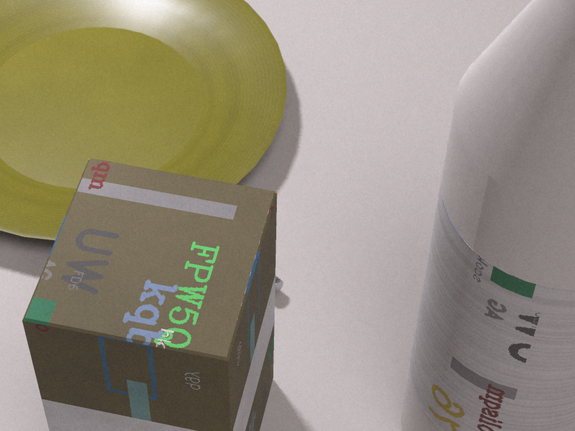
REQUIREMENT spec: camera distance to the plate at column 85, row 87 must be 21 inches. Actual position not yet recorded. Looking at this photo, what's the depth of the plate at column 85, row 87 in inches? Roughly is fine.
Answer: about 26 inches
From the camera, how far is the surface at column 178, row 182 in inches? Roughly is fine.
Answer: about 18 inches
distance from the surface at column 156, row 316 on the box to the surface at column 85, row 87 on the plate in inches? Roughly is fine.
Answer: about 10 inches
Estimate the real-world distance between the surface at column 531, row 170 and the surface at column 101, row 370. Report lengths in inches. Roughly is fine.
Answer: about 6 inches
